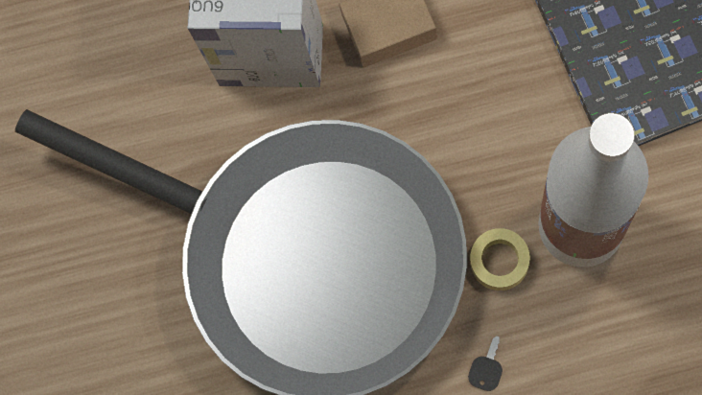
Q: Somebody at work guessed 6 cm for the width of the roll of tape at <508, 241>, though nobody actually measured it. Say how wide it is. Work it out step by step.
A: Distance from the camera ≈ 129.5 cm
Edges: (471, 259), (528, 259)
Apparent size = 528 - 471 = 57 px
Focal length ≈ 1510 px
True size = distance from the camera · apparent size / focal length = 129.5 · 57 / 1510 = 4.9 cm
